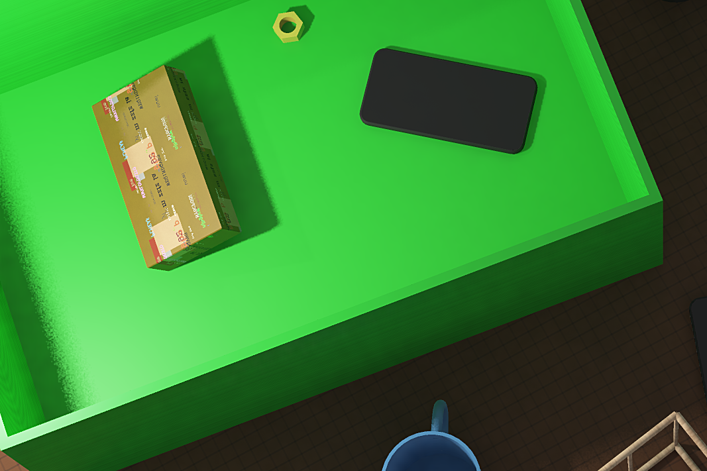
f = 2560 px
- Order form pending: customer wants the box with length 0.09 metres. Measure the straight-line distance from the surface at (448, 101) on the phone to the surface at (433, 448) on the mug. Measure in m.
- 0.34 metres
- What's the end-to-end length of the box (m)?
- 0.18 metres
